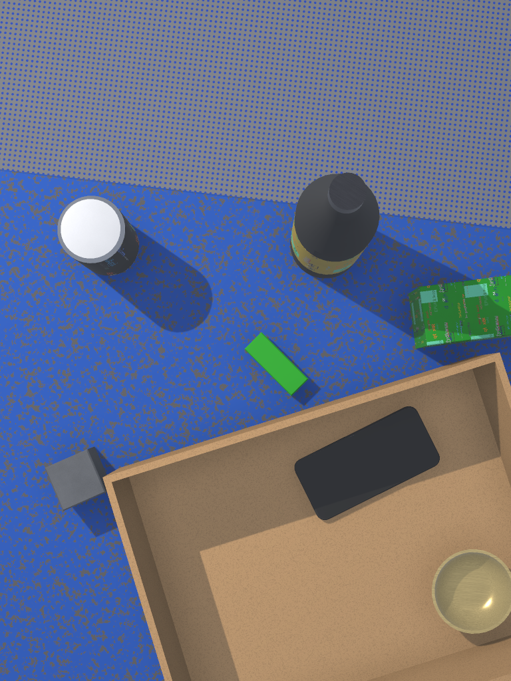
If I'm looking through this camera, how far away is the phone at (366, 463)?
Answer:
Measured from the camera, the phone at (366, 463) is 1108 mm away.
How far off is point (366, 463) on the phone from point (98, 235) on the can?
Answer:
The distance from point (98, 235) on the can to point (366, 463) on the phone is 370 mm.
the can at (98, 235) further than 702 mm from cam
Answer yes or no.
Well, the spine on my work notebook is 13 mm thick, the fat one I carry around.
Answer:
yes
